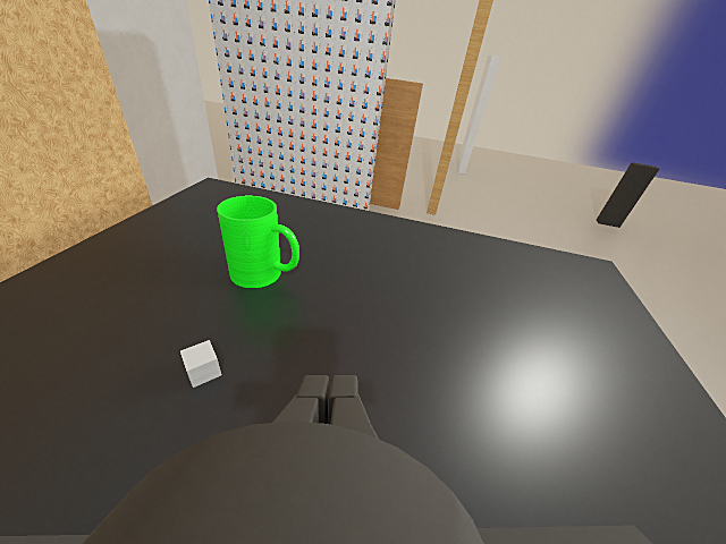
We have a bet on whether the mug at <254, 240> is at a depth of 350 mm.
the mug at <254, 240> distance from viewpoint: 392 mm
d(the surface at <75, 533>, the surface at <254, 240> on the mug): 289 mm
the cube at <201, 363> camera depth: 301 mm
